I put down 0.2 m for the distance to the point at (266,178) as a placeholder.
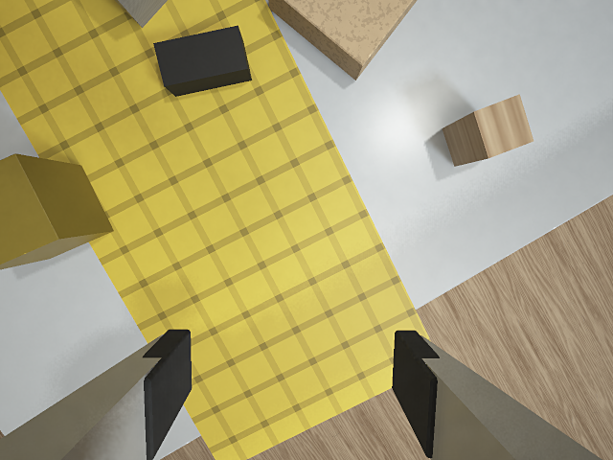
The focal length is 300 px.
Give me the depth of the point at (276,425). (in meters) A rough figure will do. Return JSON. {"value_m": 0.26}
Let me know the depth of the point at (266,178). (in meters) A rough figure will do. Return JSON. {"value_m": 0.24}
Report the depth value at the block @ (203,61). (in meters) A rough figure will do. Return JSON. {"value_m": 0.22}
